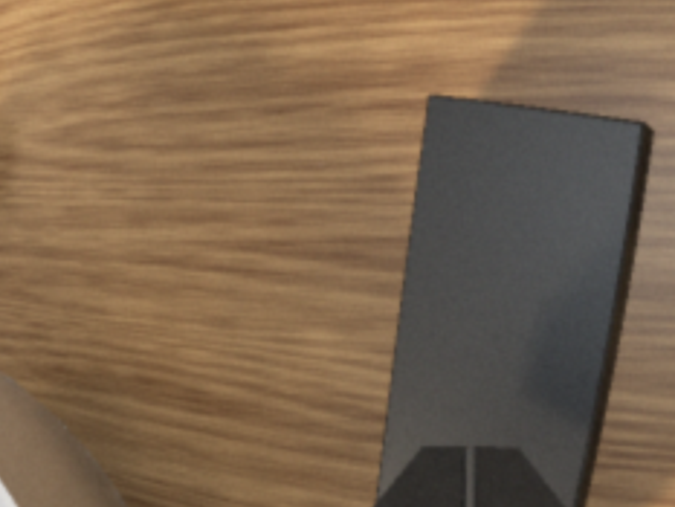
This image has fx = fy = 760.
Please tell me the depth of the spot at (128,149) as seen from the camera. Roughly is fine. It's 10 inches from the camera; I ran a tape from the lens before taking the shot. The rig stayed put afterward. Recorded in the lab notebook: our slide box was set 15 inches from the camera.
10 inches
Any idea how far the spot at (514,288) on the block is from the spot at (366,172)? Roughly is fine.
3 inches
